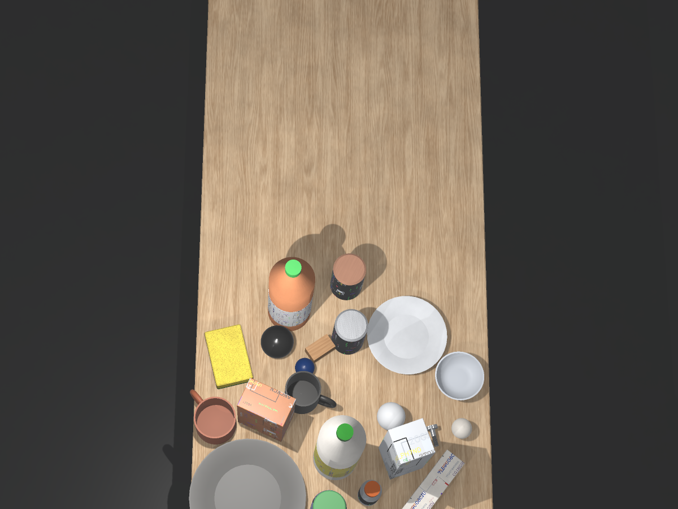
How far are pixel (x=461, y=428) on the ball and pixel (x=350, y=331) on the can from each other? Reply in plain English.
The distance is about 0.3 meters.
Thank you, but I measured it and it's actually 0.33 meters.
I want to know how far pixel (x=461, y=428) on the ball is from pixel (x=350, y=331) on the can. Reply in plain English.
It comes to 0.33 meters.
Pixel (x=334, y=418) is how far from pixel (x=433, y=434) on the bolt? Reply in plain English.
It comes to 0.34 meters.
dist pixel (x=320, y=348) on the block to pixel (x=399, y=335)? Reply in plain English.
I get 0.19 meters.
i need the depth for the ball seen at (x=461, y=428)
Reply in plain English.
2.98 meters from the camera.
